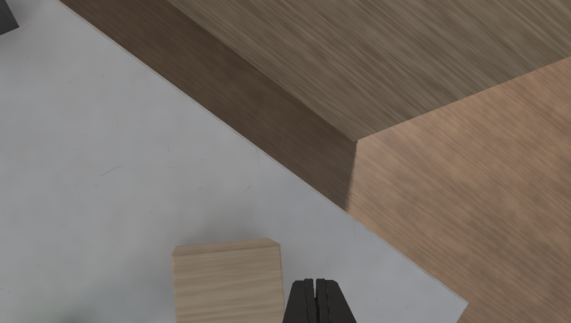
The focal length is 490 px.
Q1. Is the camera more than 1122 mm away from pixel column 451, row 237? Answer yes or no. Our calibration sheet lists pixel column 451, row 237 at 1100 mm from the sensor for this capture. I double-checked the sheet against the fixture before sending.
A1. No.

